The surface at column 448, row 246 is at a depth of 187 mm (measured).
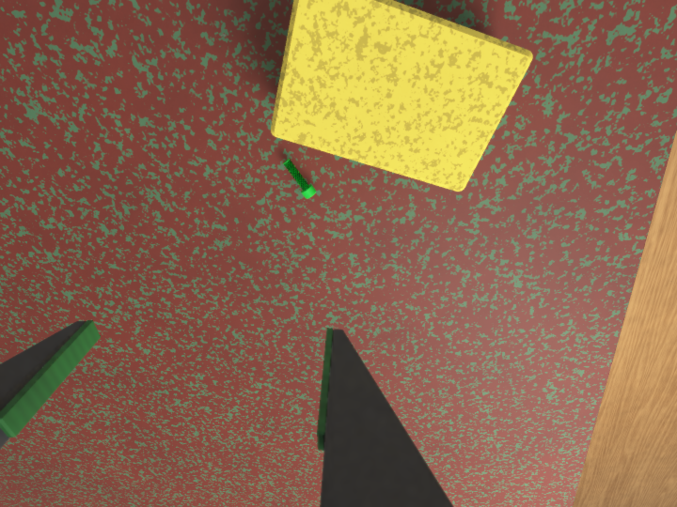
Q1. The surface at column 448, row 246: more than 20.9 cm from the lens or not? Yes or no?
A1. No

